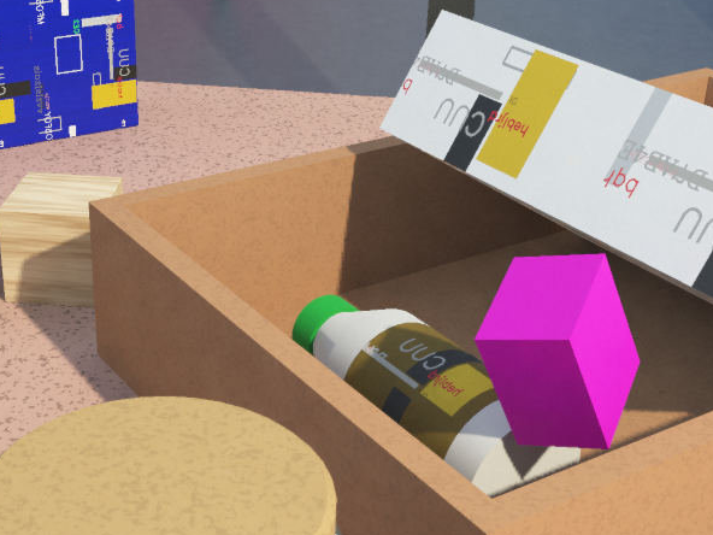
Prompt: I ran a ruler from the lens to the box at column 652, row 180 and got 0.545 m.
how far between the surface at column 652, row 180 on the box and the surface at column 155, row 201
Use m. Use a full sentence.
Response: The surface at column 652, row 180 on the box and the surface at column 155, row 201 are 0.24 m apart.

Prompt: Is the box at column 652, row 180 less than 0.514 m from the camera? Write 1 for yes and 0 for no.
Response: 0

